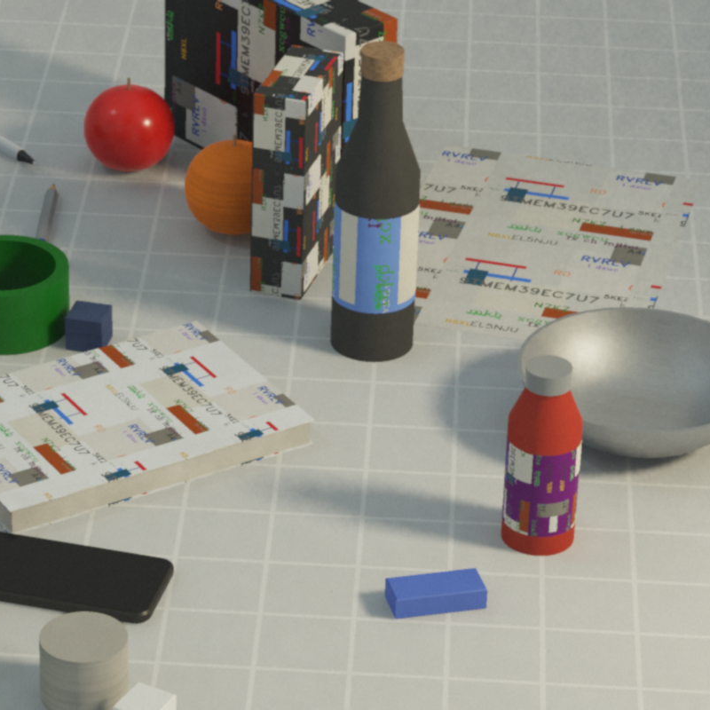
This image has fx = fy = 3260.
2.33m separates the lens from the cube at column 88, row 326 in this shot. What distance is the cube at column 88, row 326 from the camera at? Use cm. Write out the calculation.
Distance from the camera = 233.0 cm, as given
There's nothing to calculate: the depth is 233.0 cm.
